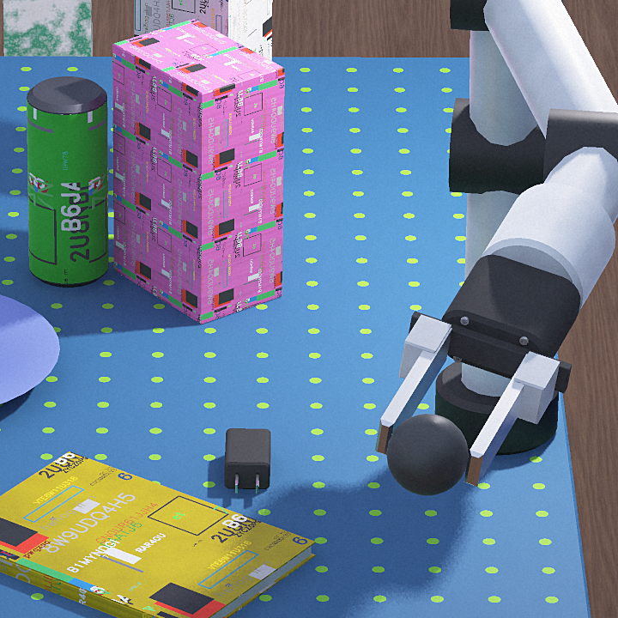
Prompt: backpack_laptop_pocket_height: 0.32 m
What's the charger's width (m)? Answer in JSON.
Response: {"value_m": 0.03}

